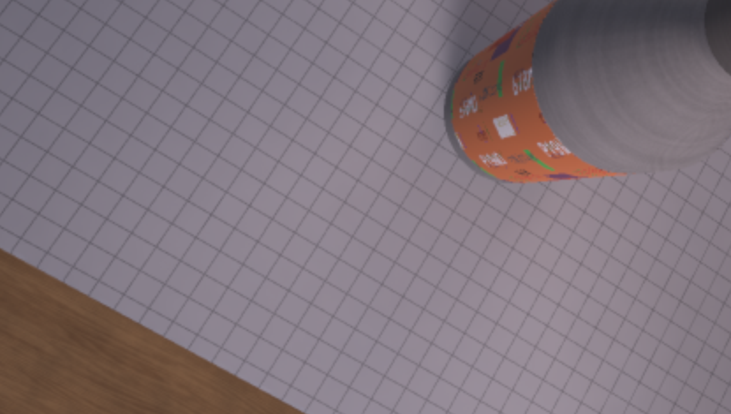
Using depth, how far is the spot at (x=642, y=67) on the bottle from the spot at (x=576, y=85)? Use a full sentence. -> A straight line from the spot at (x=642, y=67) on the bottle to the spot at (x=576, y=85) would be 2 centimetres long.
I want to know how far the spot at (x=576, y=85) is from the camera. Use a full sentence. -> The camera sees the spot at (x=576, y=85) at a depth of 21 centimetres.
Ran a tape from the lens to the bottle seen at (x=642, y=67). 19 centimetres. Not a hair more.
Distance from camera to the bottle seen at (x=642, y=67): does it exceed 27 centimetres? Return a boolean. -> False
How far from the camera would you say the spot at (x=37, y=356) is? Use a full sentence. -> Measured from the camera, the spot at (x=37, y=356) is 101 centimetres away.
